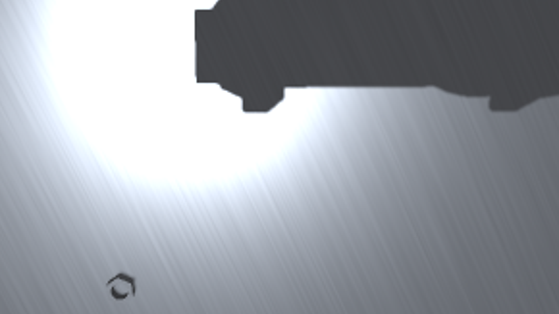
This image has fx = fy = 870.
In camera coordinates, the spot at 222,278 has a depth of 13.2 in.
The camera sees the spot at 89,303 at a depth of 13.3 in.
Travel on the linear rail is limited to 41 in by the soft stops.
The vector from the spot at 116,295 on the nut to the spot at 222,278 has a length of 1.6 in.
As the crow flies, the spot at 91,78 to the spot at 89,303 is 3.5 in.
